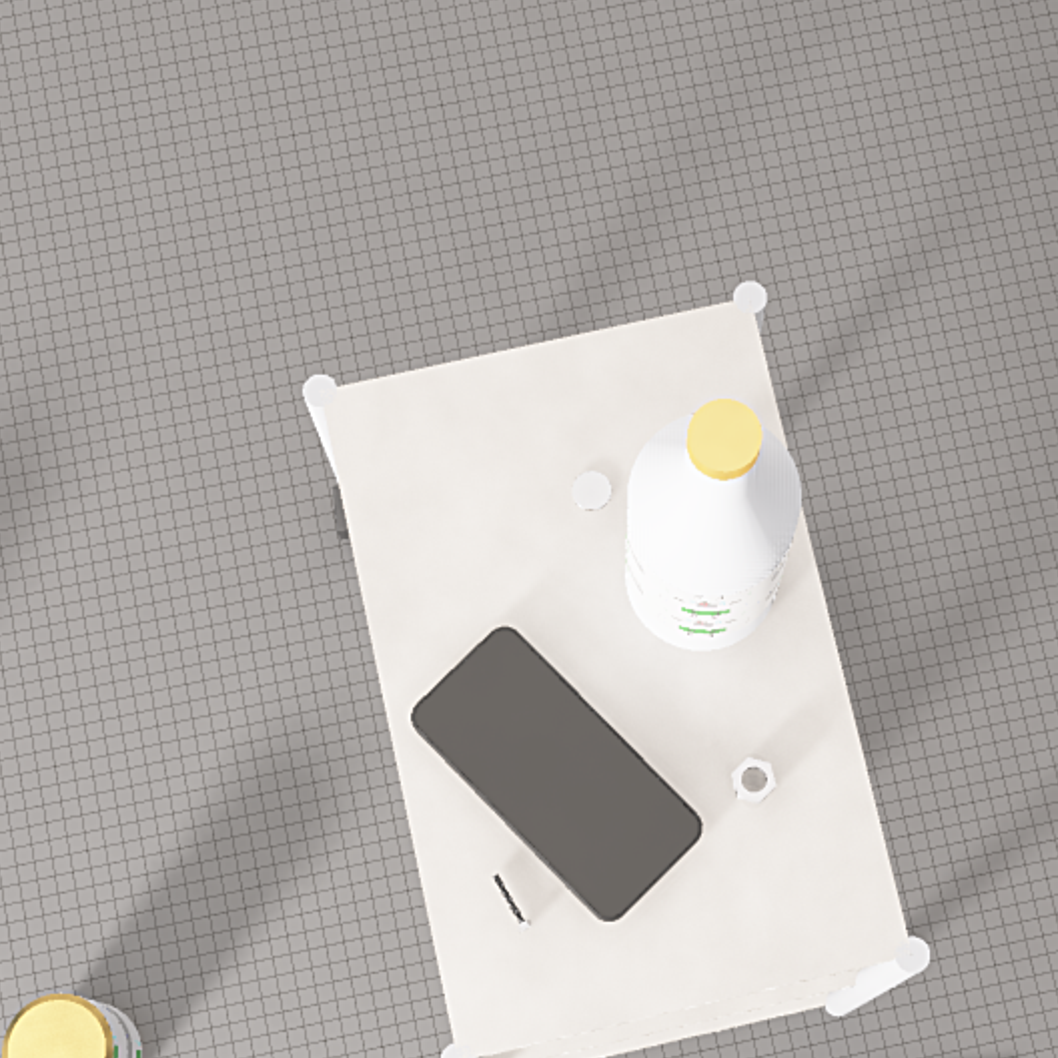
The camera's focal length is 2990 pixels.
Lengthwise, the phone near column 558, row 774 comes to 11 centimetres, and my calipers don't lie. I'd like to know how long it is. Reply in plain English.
The true length of the phone near column 558, row 774, not its pixel size, is 11 centimetres.

